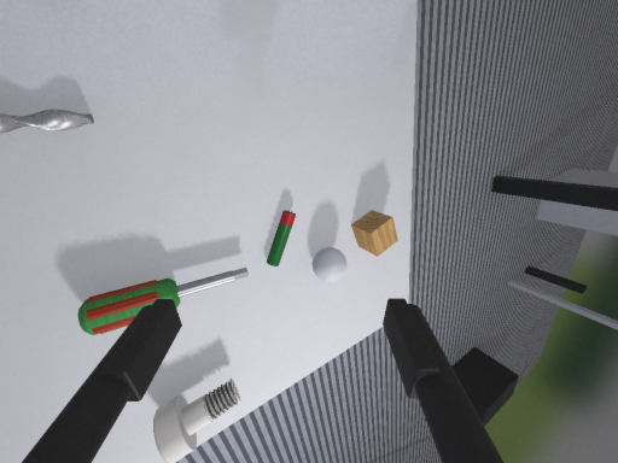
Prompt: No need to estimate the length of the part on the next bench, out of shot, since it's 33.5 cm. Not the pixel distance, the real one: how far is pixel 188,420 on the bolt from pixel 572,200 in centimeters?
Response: 202

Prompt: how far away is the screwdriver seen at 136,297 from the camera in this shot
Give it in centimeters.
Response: 14.3

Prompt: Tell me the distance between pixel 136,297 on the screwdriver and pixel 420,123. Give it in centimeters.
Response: 137.1

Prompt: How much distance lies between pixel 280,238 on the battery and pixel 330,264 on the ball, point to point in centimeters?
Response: 4.6

